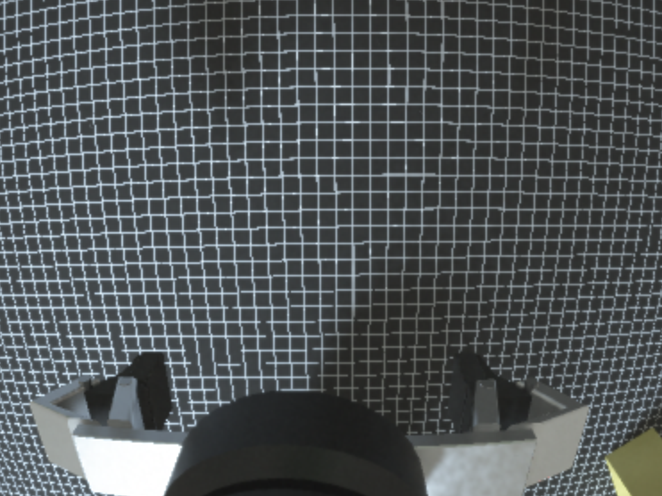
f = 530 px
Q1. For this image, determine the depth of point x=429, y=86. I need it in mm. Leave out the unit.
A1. 243

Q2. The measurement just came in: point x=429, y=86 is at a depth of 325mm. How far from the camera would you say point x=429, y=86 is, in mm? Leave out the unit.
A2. 325

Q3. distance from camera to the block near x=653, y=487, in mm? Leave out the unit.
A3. 361

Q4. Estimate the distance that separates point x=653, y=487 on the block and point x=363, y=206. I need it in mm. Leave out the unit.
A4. 344

